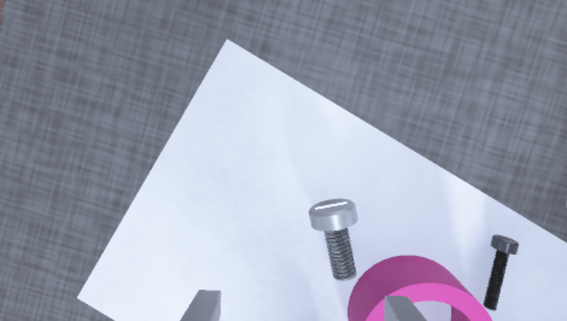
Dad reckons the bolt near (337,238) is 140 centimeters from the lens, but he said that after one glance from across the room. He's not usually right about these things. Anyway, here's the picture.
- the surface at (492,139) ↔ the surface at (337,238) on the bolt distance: 16 centimeters
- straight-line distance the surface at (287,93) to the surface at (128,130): 14 centimeters
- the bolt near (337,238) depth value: 30 centimeters
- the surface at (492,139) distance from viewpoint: 31 centimeters
